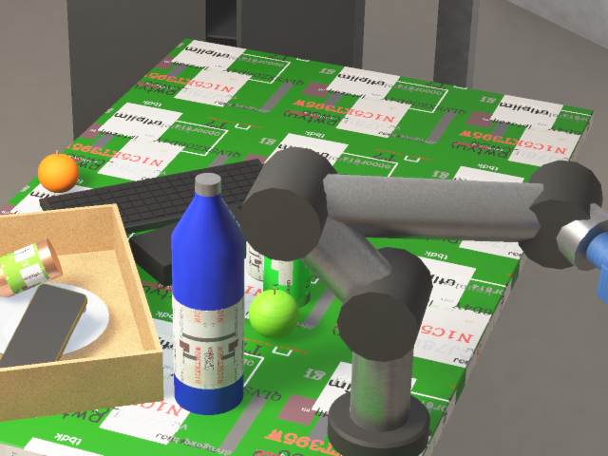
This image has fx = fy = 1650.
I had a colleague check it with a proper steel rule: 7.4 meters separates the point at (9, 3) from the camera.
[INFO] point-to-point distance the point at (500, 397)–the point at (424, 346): 2 meters
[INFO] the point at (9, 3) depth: 7.4 meters
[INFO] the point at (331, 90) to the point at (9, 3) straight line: 3.9 meters
